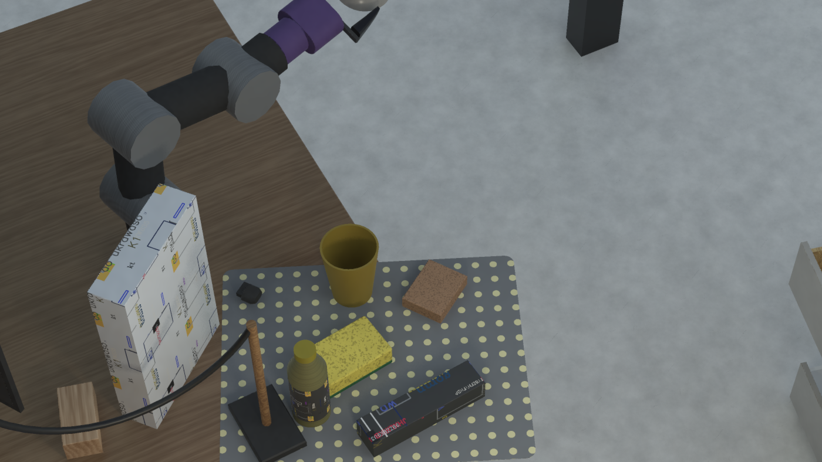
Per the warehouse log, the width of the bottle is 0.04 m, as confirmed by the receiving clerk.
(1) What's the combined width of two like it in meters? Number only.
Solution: 0.08
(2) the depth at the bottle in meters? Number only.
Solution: 1.69
